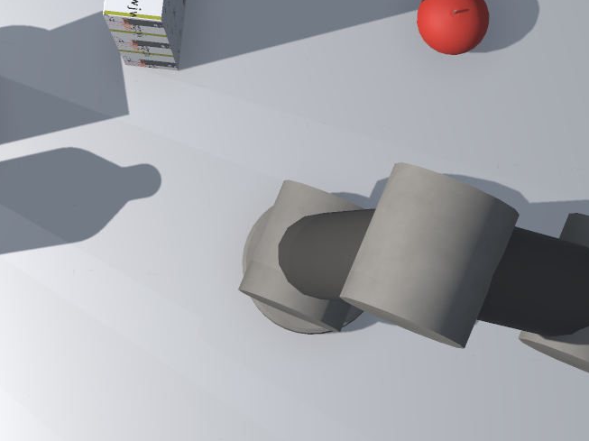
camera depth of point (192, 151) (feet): 8.9
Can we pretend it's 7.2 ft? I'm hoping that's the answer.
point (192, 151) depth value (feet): 8.9
